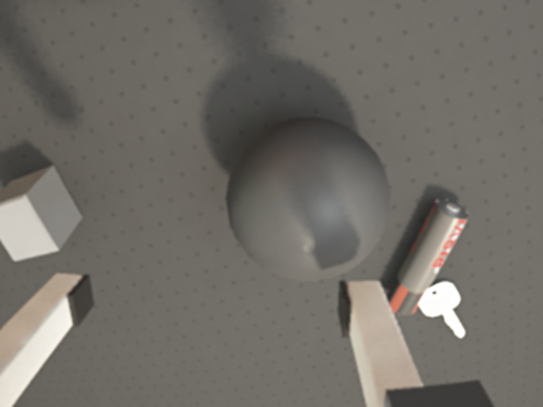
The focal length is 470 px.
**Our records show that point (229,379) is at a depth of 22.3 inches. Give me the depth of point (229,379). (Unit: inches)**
22.3 inches.

